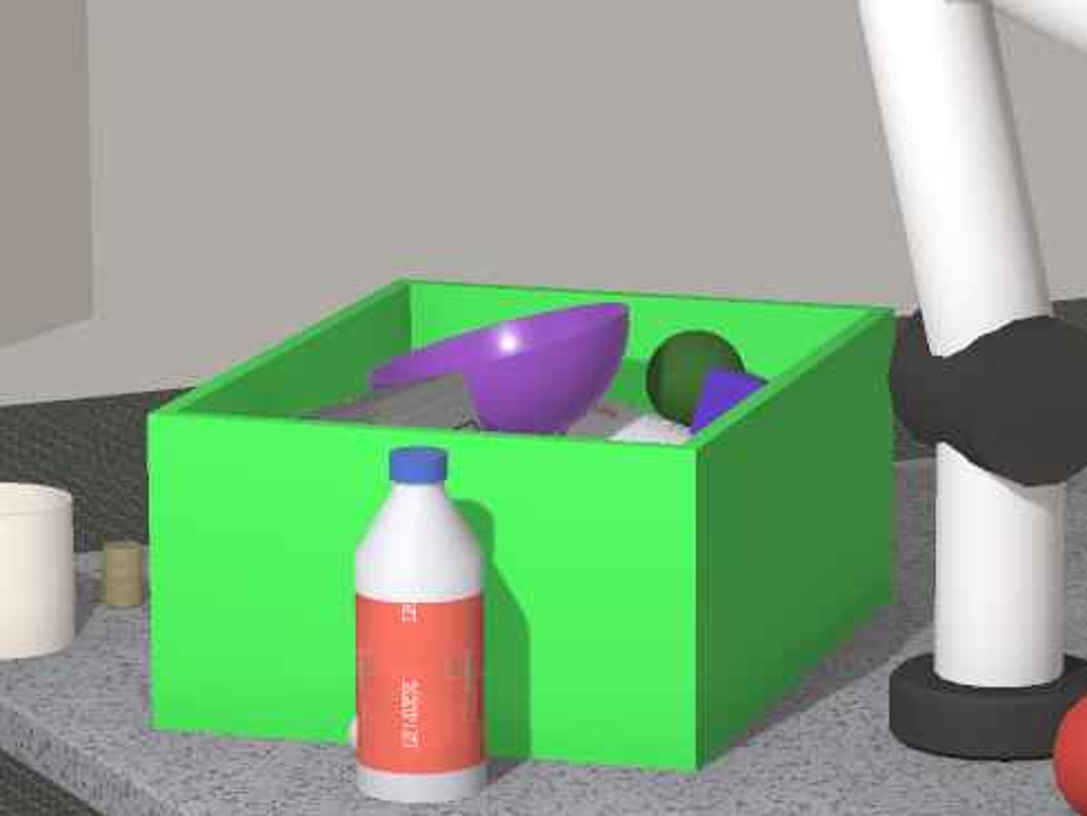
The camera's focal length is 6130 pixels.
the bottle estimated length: 0.18 metres.
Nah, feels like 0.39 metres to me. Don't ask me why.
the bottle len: 0.18 metres.
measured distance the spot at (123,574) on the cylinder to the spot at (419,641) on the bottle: 0.46 metres.
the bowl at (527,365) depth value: 3.32 metres.
